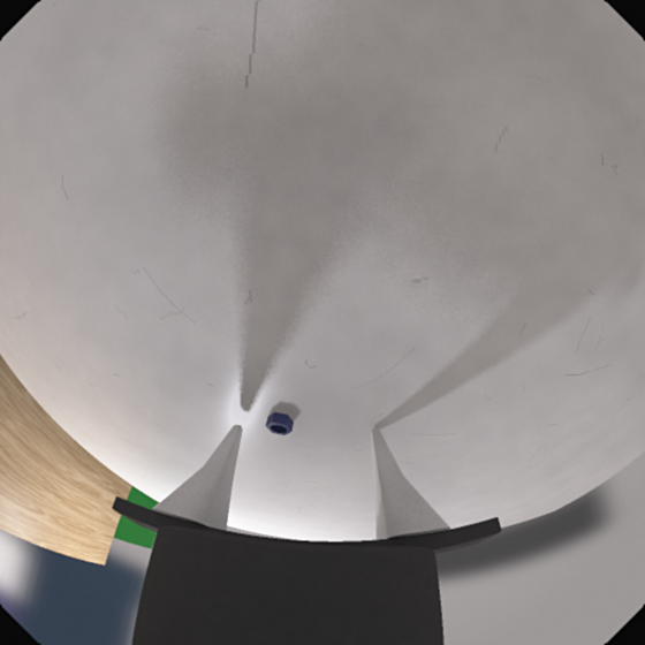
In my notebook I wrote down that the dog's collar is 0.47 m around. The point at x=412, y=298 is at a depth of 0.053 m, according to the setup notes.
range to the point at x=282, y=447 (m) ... 0.102
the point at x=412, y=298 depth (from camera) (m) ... 0.053
